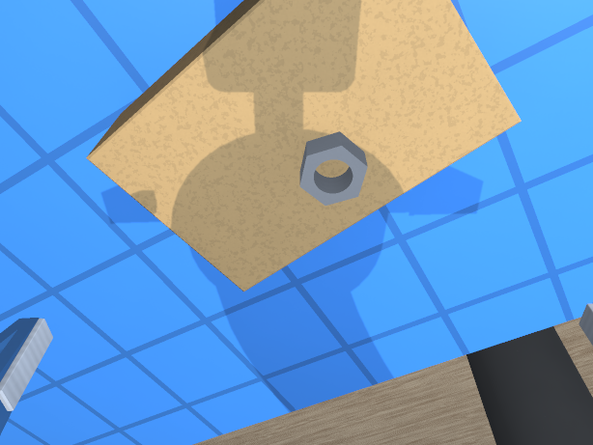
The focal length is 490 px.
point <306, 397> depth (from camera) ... 300 mm.
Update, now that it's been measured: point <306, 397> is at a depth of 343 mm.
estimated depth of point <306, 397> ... 343 mm.
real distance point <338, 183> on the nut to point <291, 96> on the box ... 37 mm.
